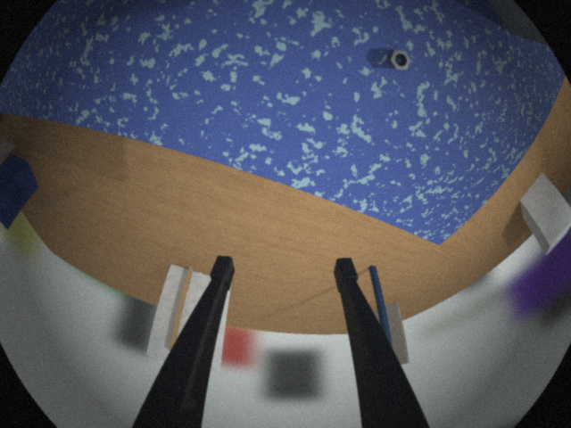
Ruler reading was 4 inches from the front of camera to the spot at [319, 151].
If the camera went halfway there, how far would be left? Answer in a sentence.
Going by the figure you gave, it's 2 inches.
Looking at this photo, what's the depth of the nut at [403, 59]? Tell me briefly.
2.3 inches.
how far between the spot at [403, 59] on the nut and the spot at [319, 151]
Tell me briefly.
2.7 inches
